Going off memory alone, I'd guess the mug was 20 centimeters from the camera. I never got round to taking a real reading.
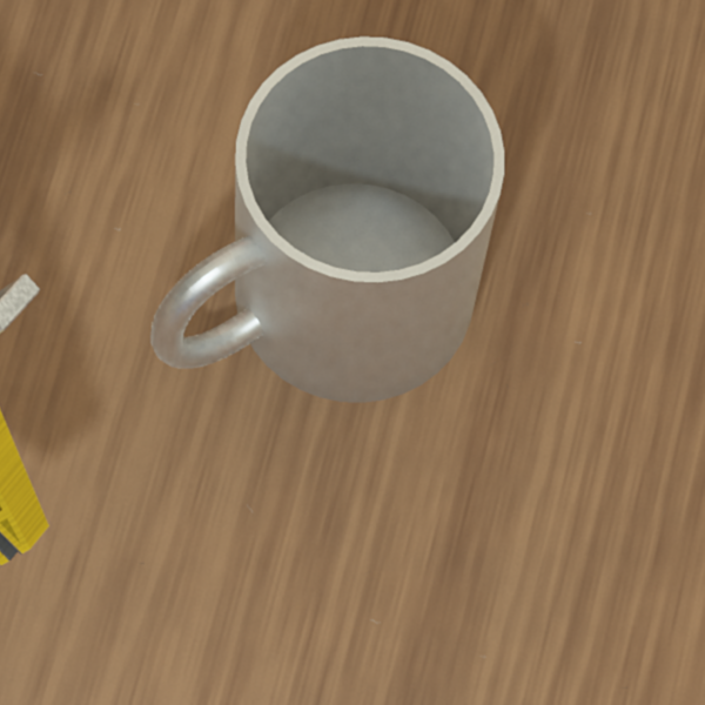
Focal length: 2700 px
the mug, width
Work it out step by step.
Distance from the camera: about 79.4 cm
Endpoints: (235, 192), (487, 250)
Apparent span = sqrt((487 - 235)^2 + (250 - 192)^2) = 259 px
Real span = distance from the camera * apparent span / focal length = 79.4 * 259 / 2700 = 7.6 cm
